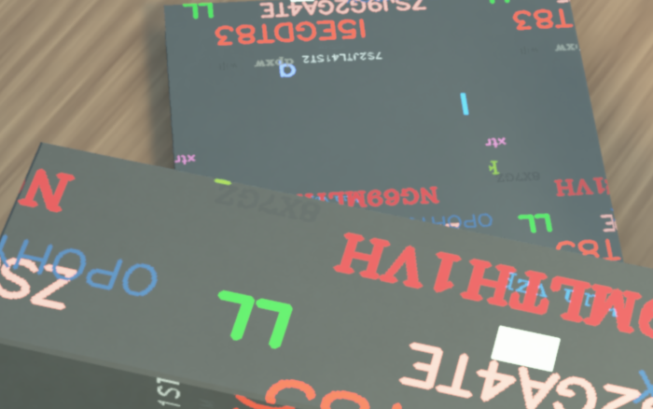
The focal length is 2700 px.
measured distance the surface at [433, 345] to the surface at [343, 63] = 0.42 m
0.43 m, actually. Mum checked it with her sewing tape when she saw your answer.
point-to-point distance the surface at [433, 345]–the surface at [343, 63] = 0.43 m
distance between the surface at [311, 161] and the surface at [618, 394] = 0.41 m
